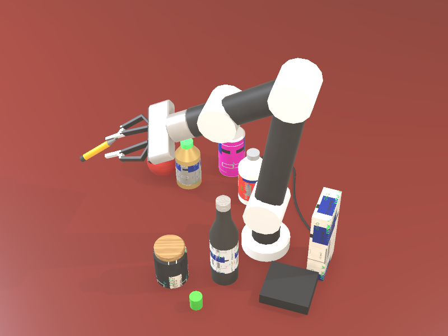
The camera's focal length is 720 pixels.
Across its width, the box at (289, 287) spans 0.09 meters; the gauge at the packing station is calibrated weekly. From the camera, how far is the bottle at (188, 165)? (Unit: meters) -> about 1.45 meters
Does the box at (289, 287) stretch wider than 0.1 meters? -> no
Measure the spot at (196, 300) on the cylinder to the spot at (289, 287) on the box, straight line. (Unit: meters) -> about 0.17 meters
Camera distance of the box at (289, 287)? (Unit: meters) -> about 1.28 meters
